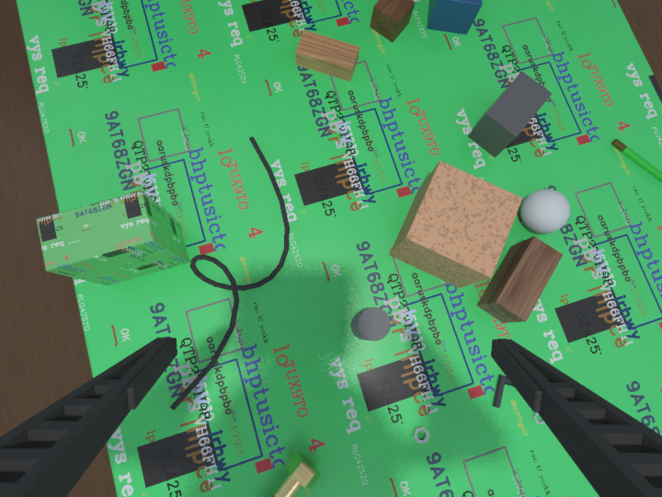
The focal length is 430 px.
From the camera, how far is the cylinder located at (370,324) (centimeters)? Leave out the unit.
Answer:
34.6
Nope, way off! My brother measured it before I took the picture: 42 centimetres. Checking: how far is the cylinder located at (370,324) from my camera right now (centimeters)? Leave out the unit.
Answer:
42
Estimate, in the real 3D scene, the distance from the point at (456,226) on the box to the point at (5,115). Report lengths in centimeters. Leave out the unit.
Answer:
191.2
